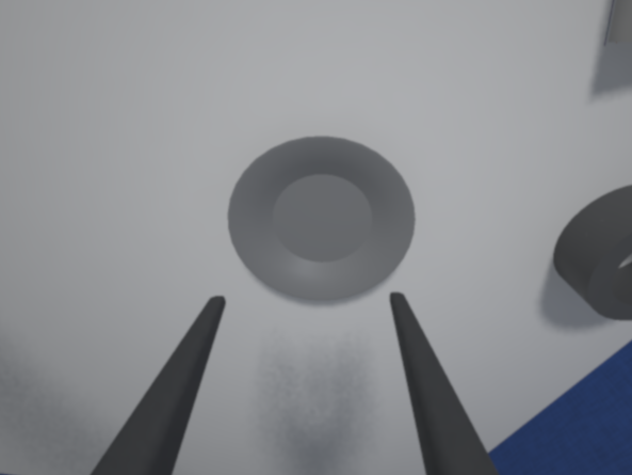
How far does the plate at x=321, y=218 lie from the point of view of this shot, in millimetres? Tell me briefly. It's 276mm away.
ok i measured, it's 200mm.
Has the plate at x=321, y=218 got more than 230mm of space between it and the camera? No
